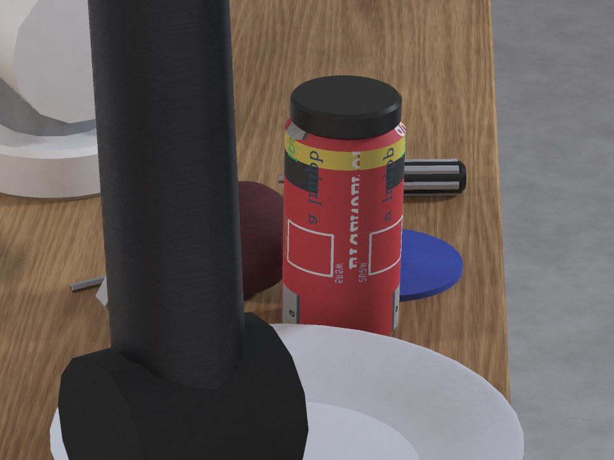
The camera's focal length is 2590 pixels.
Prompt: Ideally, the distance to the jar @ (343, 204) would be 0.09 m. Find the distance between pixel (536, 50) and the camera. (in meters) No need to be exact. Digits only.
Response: 3.81

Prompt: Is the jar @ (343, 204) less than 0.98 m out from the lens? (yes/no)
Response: No

